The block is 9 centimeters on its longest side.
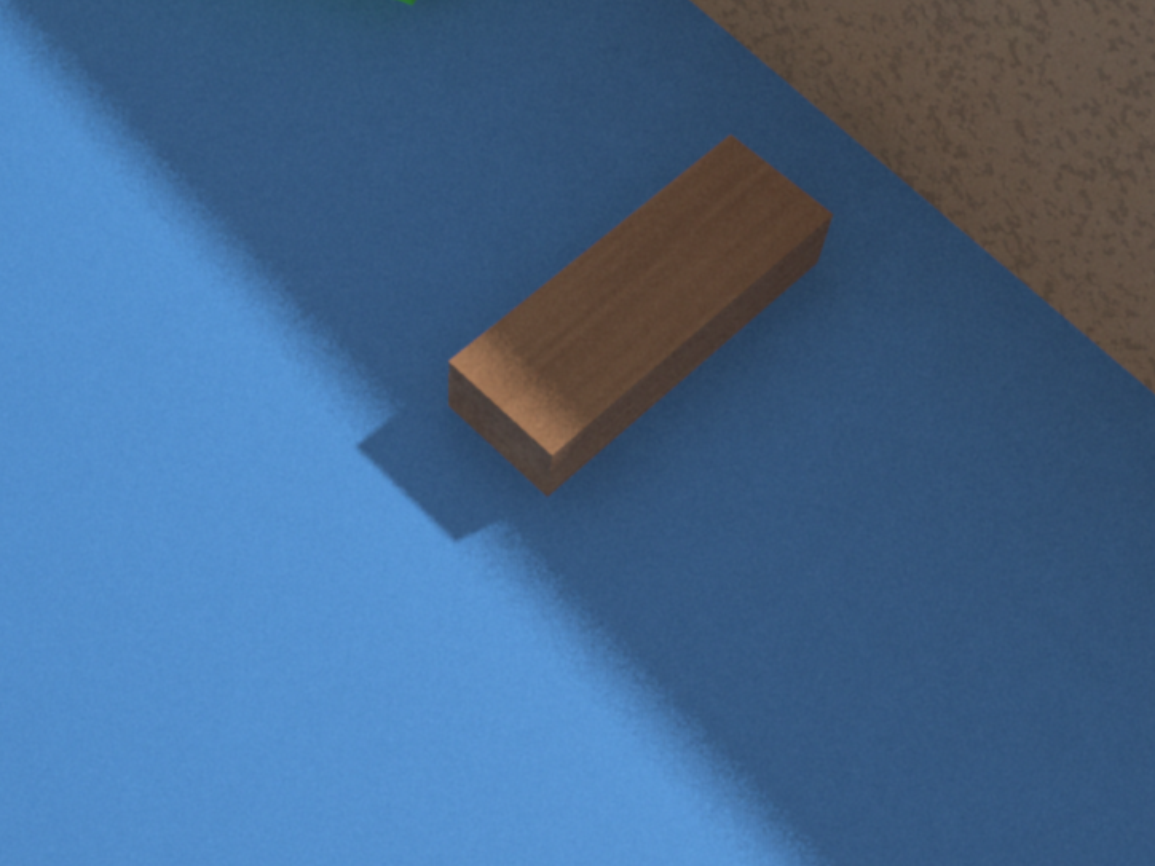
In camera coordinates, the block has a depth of 37 centimeters.
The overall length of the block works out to 9 centimeters.
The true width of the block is 4 centimeters.
